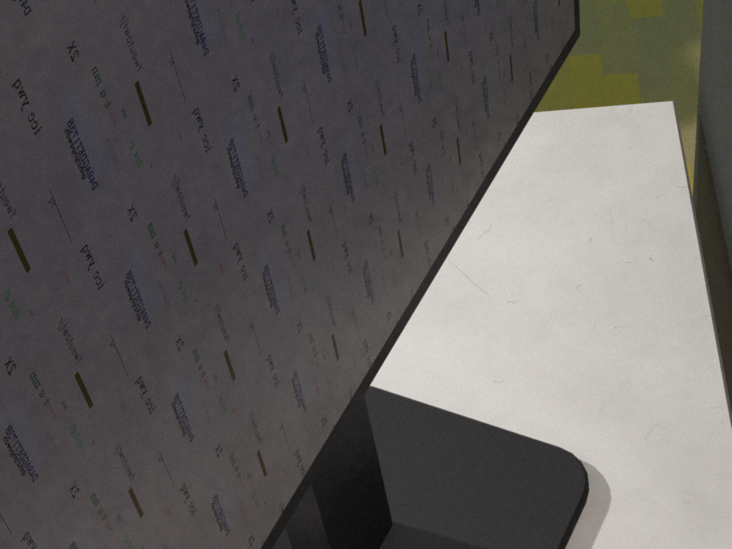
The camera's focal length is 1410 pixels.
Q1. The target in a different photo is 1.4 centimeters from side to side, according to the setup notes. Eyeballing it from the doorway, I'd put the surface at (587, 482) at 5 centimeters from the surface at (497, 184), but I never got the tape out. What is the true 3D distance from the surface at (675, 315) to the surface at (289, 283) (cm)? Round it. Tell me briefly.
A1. About 37 centimeters, straight-line.

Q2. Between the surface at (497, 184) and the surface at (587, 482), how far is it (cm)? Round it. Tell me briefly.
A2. That's roughly 25 centimeters.

